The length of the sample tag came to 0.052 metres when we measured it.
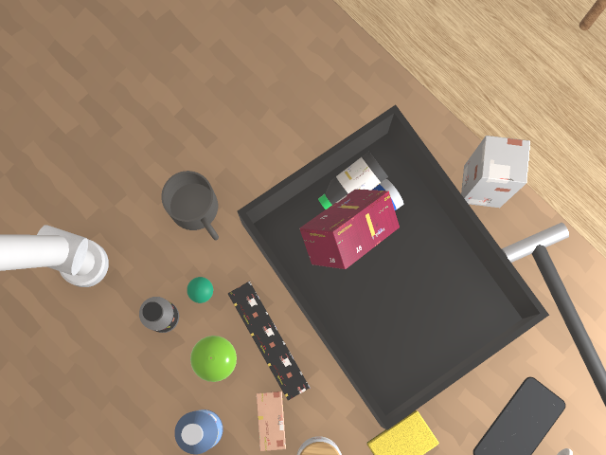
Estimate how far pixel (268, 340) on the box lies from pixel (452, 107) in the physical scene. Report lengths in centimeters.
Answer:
Roughly 107 centimetres
